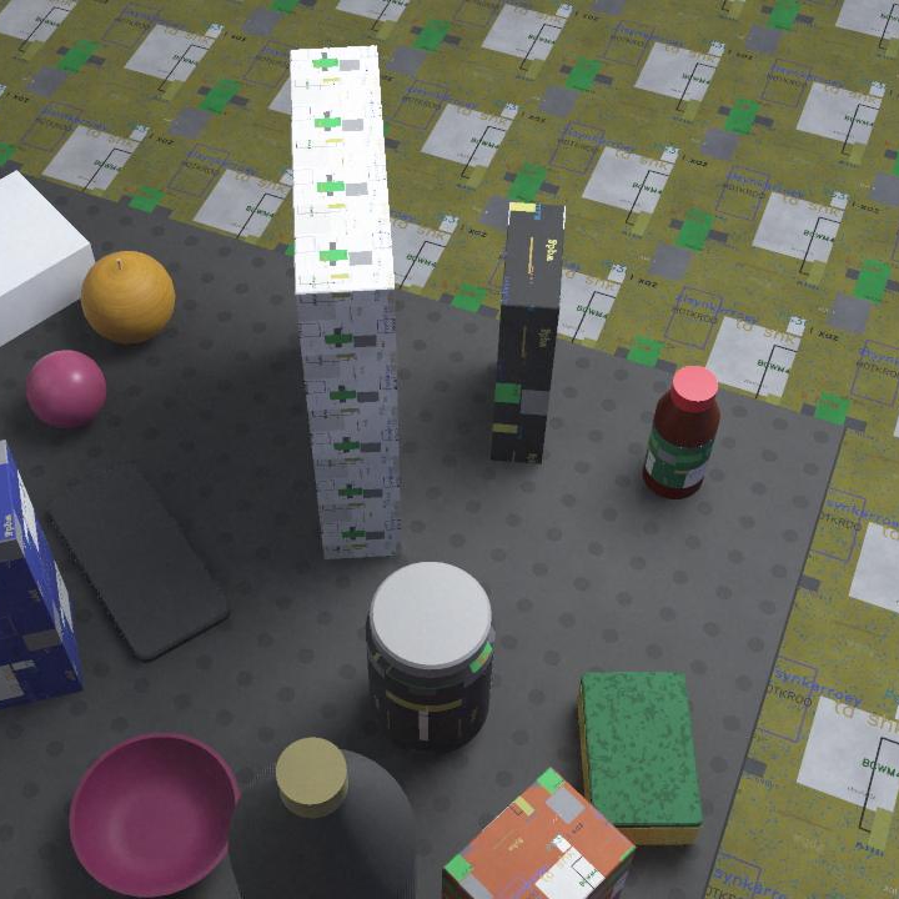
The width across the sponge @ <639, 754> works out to 70 mm.
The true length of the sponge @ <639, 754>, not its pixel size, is 107 mm.
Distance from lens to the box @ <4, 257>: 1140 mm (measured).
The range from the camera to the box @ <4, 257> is 1140 mm.
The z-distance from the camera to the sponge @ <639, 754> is 911 mm.
